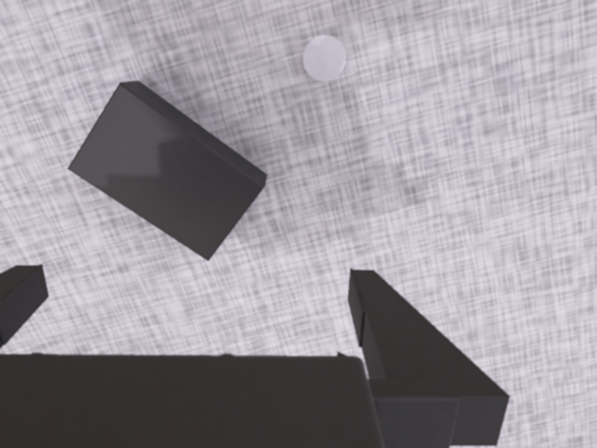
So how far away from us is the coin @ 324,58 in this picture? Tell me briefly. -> The coin @ 324,58 is at a depth of 20.4cm.
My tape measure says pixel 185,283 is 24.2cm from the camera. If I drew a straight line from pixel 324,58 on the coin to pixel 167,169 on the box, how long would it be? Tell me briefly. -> Straight-line distance, pixel 324,58 on the coin to pixel 167,169 on the box: 8.6cm.
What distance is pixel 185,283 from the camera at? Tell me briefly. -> In camera coordinates, pixel 185,283 has a depth of 24.2cm.
